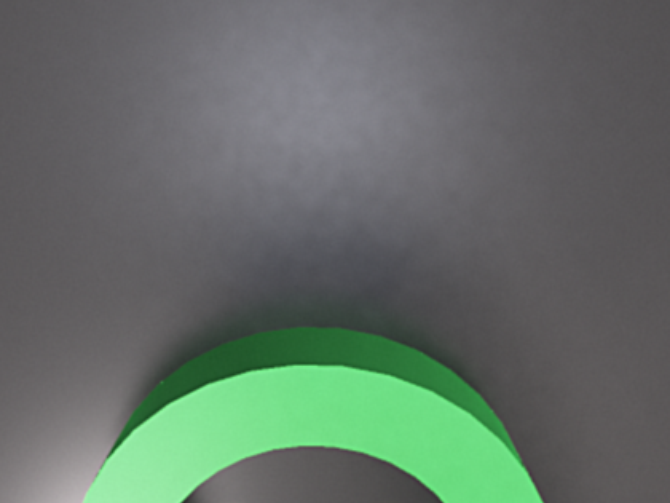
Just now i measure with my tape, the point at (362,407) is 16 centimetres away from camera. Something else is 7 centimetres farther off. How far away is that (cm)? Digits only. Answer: 23
